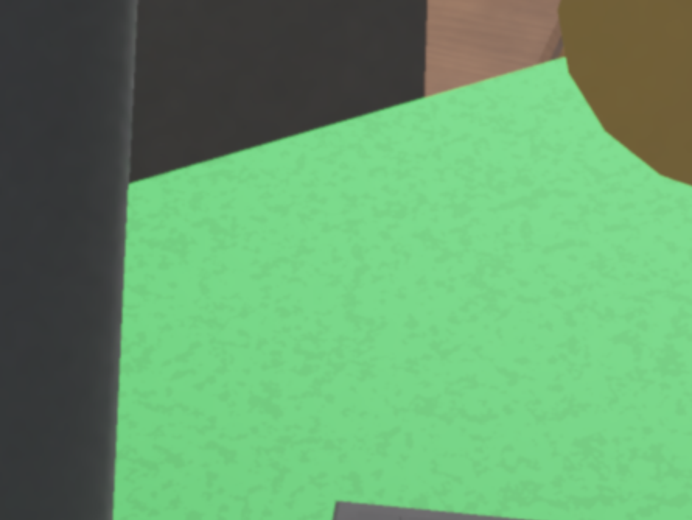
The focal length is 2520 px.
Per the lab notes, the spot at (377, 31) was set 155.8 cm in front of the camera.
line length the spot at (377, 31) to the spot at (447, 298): 53.3 cm
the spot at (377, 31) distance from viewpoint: 155.8 cm
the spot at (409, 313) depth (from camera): 104.1 cm
